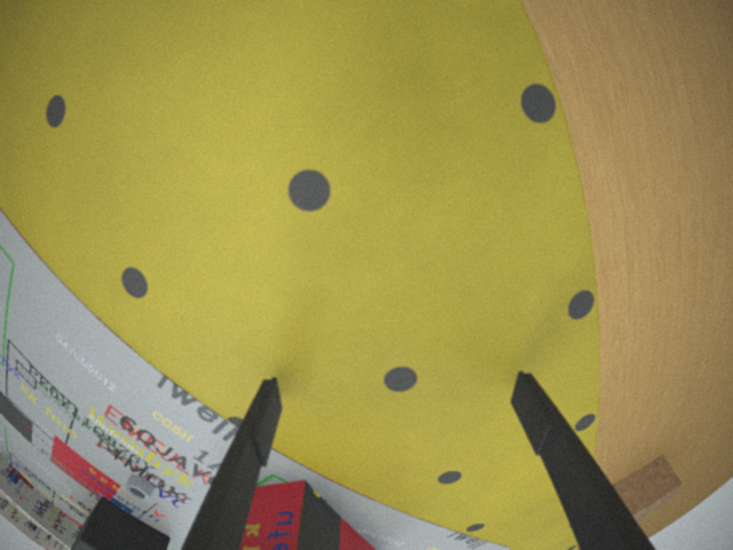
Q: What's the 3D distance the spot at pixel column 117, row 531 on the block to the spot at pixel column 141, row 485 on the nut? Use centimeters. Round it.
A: about 7 cm
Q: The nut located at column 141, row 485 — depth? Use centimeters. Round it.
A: about 12 cm
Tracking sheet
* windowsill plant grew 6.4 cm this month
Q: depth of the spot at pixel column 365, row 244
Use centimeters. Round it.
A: about 8 cm
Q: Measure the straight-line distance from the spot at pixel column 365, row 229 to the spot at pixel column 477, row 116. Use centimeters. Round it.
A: about 4 cm
